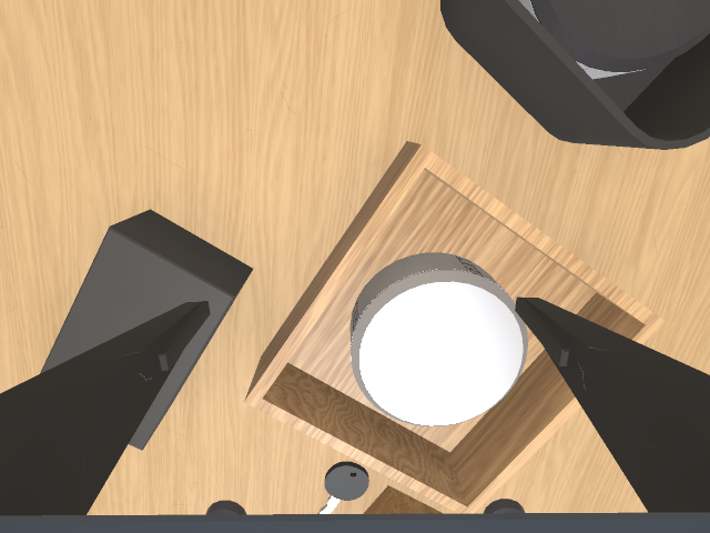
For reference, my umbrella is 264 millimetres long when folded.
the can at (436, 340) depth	190 millimetres.
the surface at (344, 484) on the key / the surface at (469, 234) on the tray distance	175 millimetres.
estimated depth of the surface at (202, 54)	185 millimetres.
